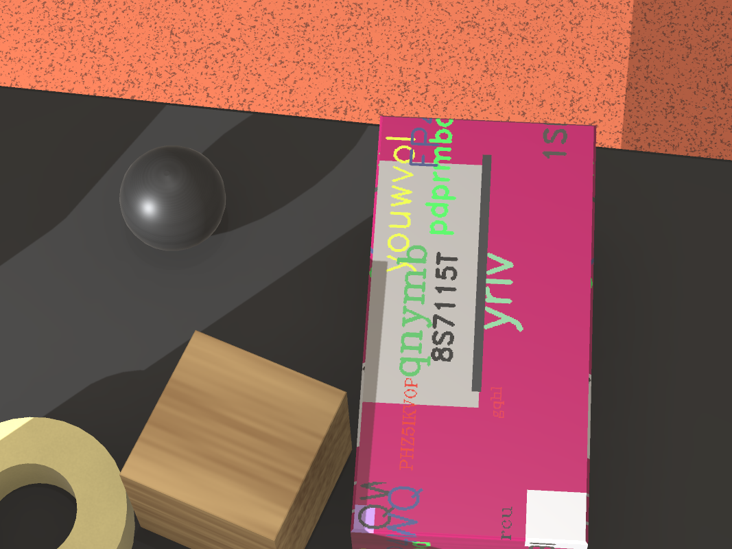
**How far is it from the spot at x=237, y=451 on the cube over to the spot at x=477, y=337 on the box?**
80 mm

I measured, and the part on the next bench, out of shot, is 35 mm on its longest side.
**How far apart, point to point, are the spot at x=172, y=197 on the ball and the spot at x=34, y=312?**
65 mm

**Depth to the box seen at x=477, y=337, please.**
590 mm

